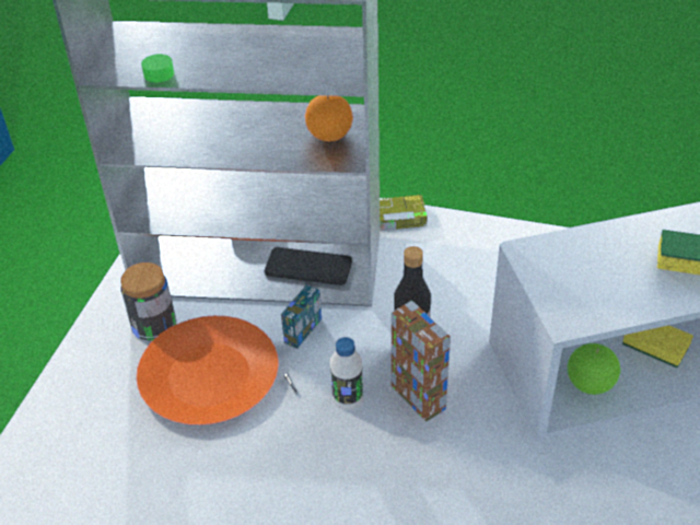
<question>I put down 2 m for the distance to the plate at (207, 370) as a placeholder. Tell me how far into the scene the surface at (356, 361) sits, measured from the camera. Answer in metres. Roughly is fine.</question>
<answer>1.5 m.</answer>
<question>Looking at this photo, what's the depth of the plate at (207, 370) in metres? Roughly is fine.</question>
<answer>1.6 m.</answer>
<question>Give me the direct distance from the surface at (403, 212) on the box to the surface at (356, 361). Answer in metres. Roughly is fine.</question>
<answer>0.5 m.</answer>
